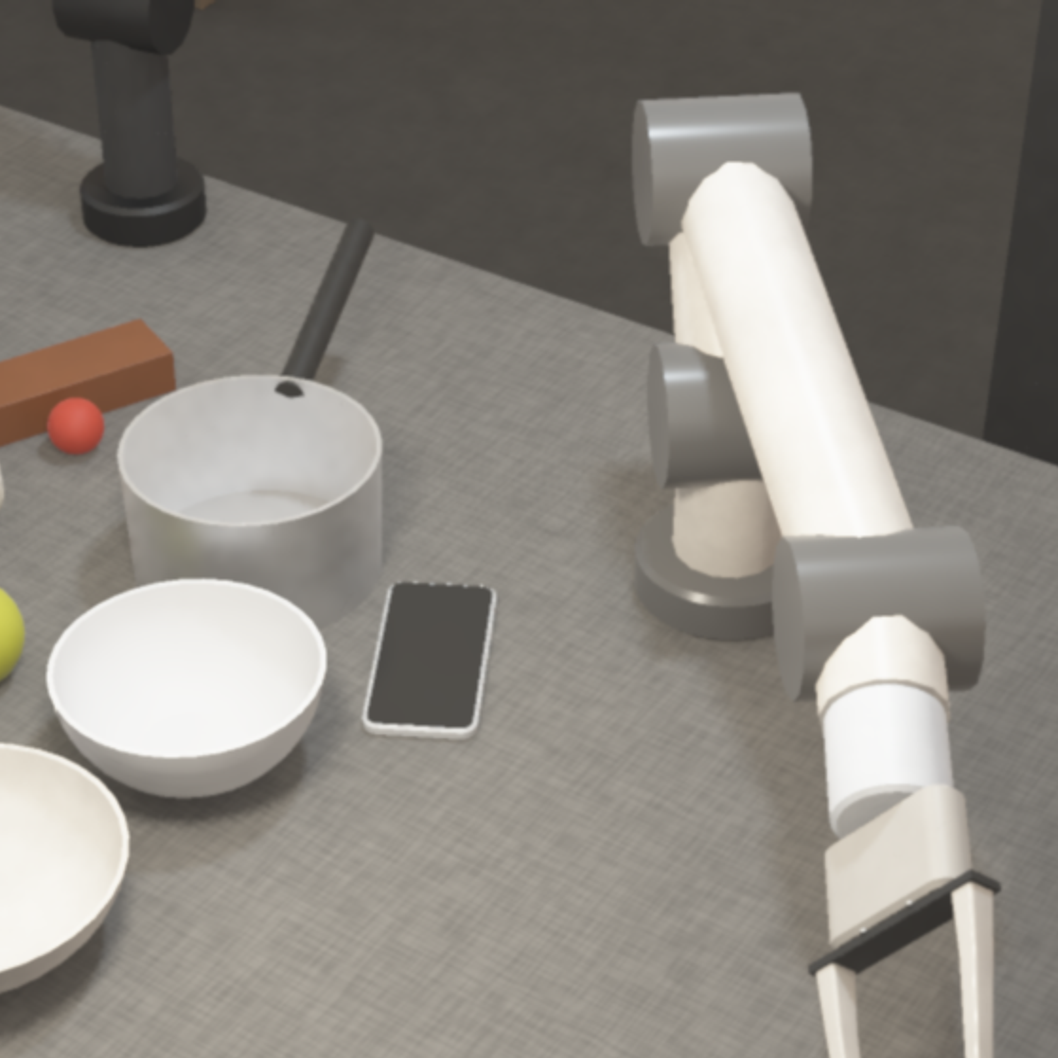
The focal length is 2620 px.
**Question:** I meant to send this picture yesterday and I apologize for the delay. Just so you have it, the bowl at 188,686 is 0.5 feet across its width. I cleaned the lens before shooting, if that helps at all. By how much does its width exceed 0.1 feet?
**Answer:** 0.4 feet.

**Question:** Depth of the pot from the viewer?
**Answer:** 5.5 feet.

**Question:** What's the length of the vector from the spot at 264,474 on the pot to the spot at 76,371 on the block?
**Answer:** 0.5 feet.

